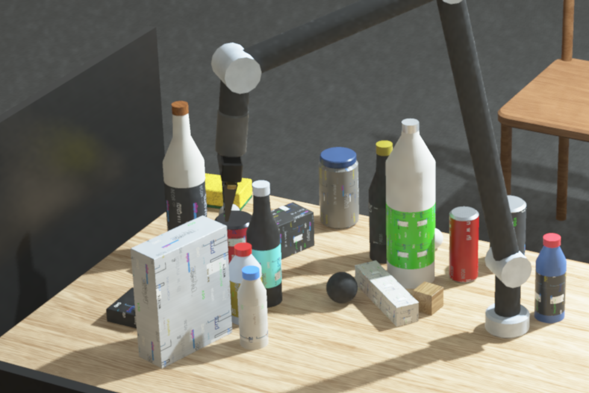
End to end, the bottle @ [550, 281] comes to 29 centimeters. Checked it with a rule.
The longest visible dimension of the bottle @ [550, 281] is 29 centimeters.
